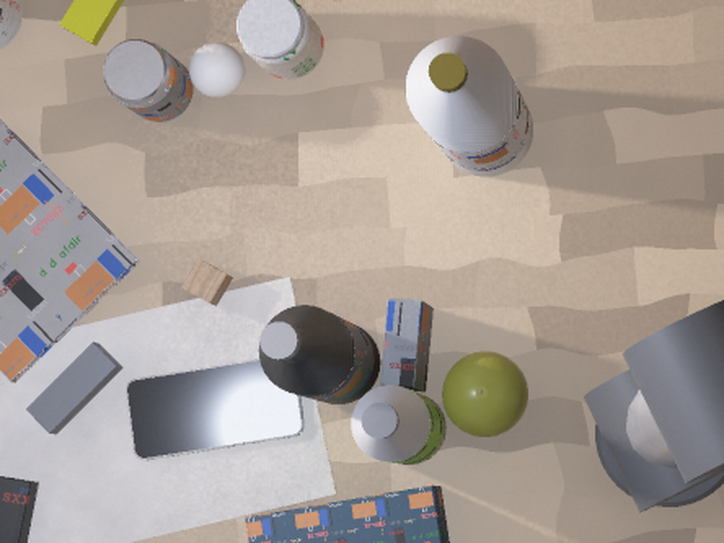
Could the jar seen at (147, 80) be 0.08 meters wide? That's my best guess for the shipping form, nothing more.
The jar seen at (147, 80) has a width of 0.06 meters.
